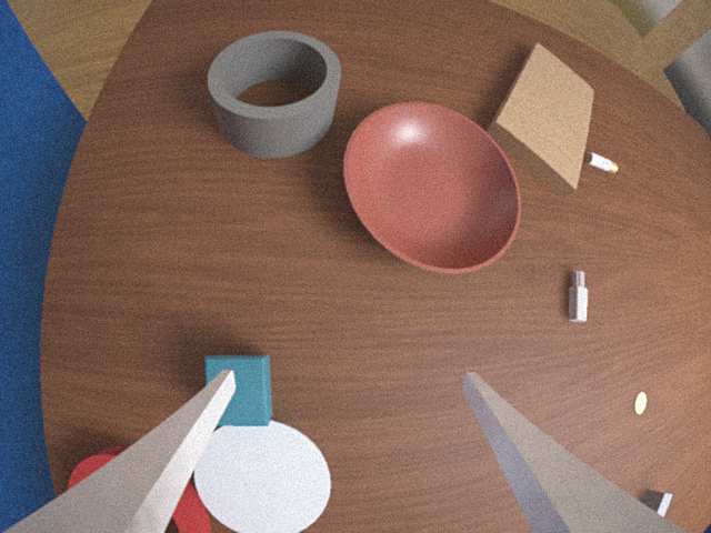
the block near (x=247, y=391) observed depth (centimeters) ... 16
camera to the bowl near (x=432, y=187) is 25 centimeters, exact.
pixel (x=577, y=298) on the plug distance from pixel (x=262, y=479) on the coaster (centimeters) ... 28
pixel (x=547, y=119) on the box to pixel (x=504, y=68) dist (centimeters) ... 9
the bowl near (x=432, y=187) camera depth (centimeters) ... 25
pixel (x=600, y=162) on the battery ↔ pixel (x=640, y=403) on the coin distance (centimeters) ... 28
